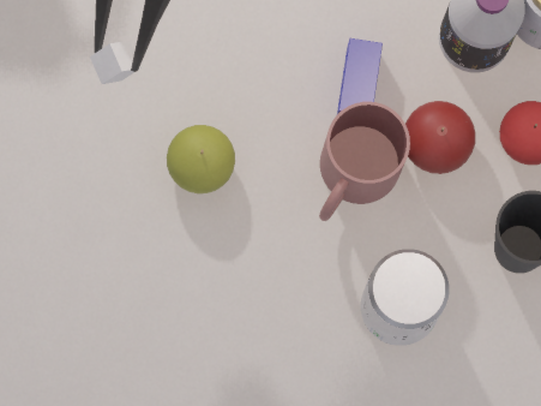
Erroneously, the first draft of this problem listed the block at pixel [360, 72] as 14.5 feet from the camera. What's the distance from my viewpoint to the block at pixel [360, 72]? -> 12.4 feet.
